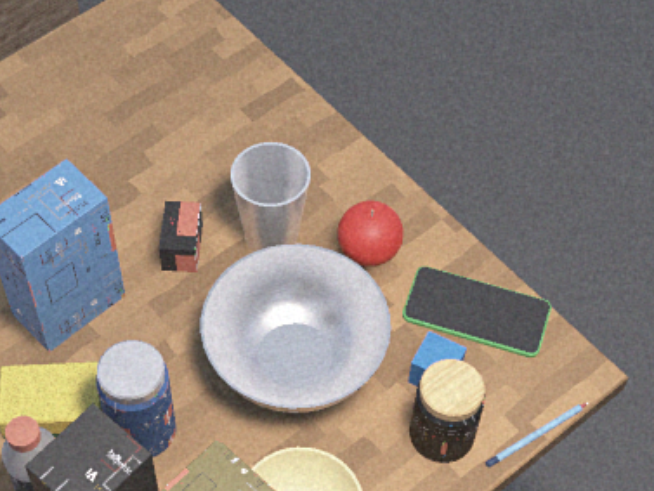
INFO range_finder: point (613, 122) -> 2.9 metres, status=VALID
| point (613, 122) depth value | 2.9 metres |
